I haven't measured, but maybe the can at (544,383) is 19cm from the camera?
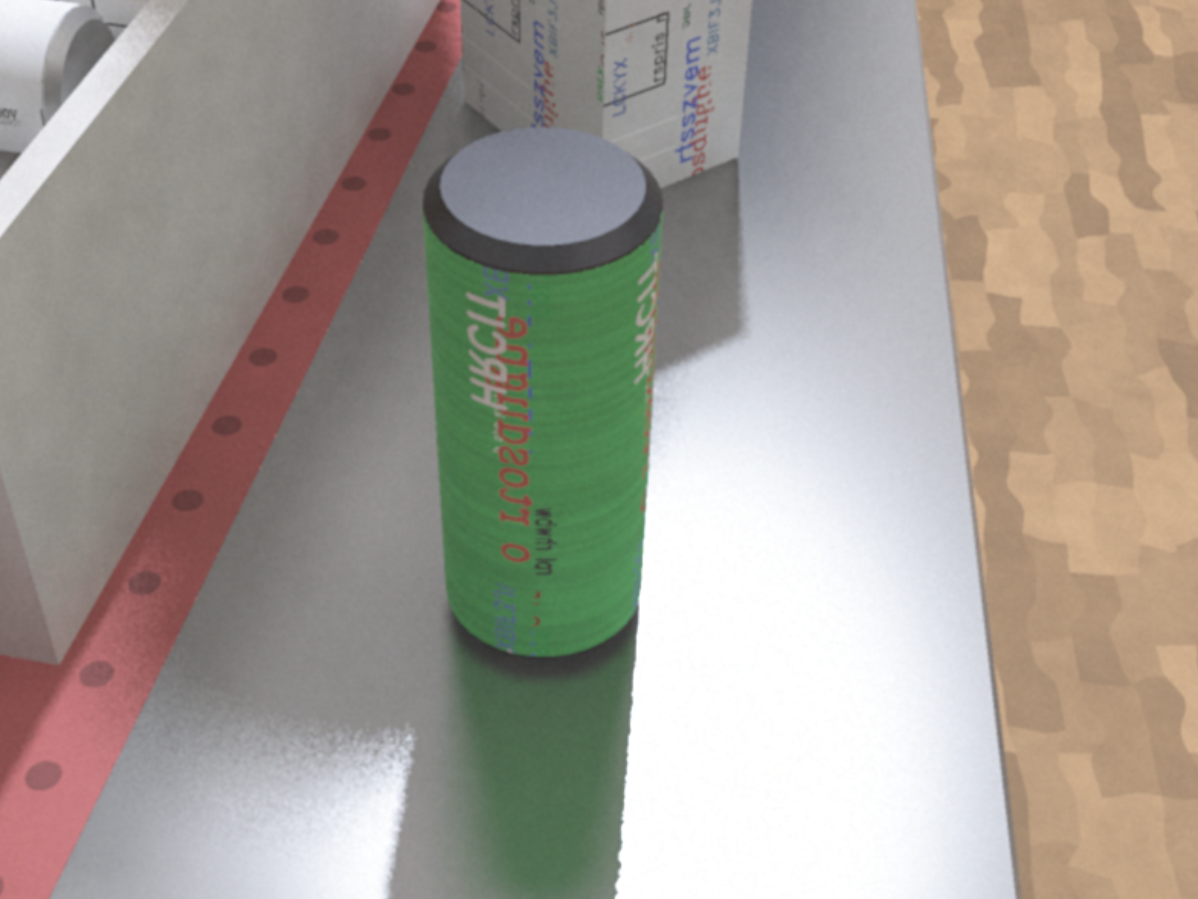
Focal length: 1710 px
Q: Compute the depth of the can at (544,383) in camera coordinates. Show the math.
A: Actual size ≈ 5.1 cm
Edges: (434, 393), (652, 393)
Size in the image = 652 − 434 = 218 px
Distance from the camera = focal length × actual size / size in the image = 1710 × 5.1 / 218 = 40.0 cm
